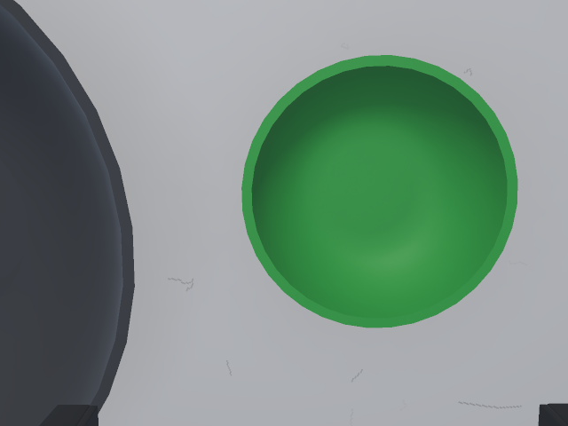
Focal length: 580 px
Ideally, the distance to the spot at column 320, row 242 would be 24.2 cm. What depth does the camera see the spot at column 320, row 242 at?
approximately 19.3 cm
